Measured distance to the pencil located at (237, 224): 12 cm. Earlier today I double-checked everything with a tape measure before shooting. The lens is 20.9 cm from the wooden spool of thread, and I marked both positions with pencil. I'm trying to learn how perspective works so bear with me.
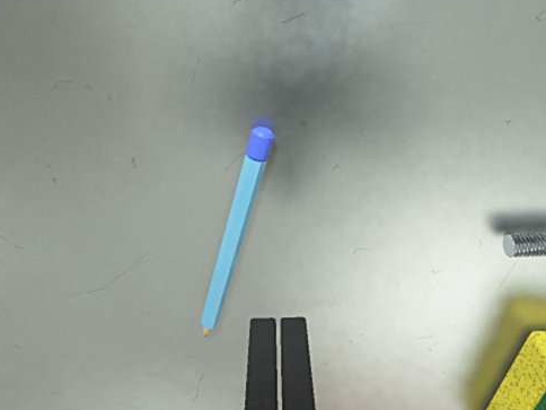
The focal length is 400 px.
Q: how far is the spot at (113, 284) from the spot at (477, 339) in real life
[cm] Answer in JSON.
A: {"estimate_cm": 13.1}
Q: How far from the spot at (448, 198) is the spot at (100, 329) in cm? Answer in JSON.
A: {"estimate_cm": 13}
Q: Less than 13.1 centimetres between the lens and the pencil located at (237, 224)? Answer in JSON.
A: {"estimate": true}
